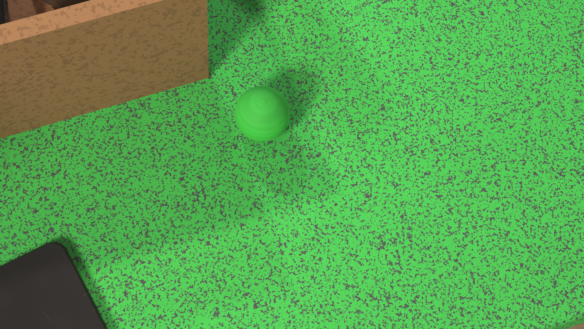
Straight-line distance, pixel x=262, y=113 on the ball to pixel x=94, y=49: 4.8 inches.
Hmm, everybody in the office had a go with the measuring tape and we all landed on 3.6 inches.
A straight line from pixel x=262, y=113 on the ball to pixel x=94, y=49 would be 3.6 inches long.
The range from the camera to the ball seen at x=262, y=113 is 21.1 inches.
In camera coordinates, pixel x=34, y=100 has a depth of 20.8 inches.
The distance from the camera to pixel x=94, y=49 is 19.9 inches.
